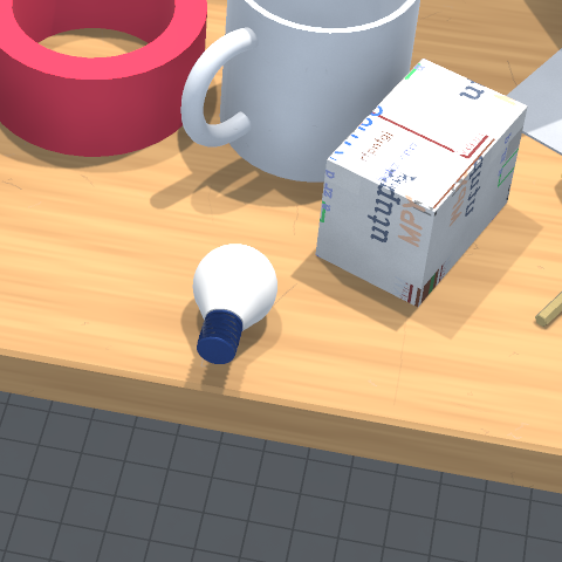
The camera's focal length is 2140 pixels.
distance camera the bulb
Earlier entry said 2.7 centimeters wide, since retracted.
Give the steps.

Physical size ≈ 3.2 cm
Opposite edges: (197, 303), (273, 303)
Size in the image = 273 - 197 = 76 px
Depth = focal length × physical size / size in the image = 2140 × 3.2 / 76 = 90.1 cm
